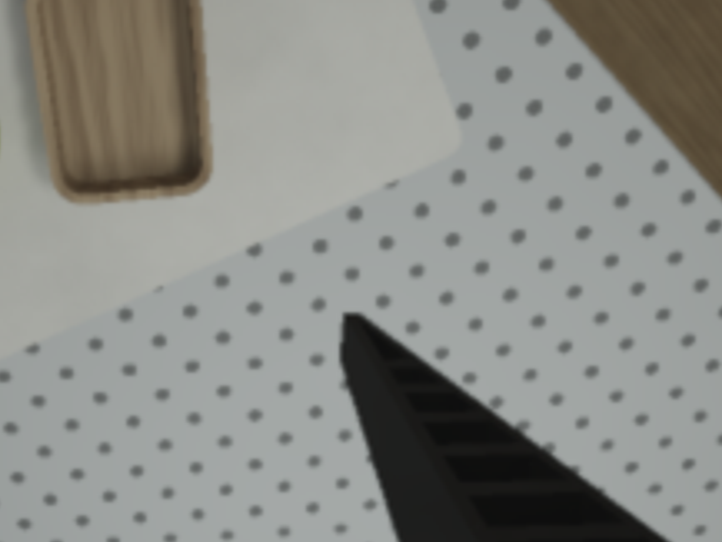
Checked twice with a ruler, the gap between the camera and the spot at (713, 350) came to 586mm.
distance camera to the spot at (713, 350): 586mm
